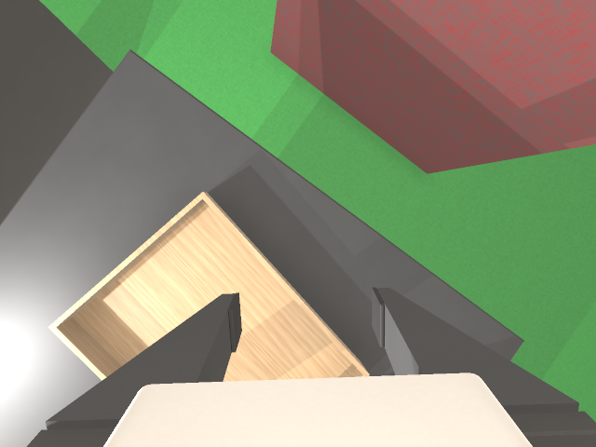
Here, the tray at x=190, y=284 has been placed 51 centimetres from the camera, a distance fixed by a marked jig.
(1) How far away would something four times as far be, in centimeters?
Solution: 204 centimetres
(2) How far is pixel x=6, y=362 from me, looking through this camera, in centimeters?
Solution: 49.3 centimetres
